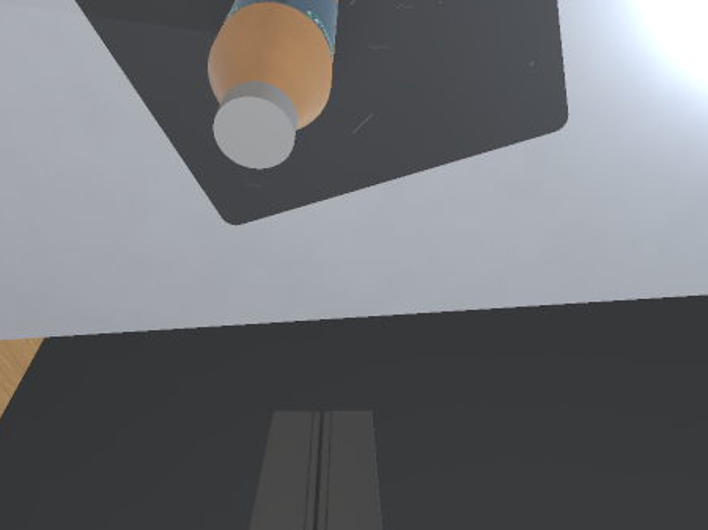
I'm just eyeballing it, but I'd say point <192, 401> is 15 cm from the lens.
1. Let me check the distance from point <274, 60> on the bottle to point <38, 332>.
44.8 cm
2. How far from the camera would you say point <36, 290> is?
49 cm
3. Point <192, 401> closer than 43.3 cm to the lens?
Nope
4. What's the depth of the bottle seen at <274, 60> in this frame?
21 cm
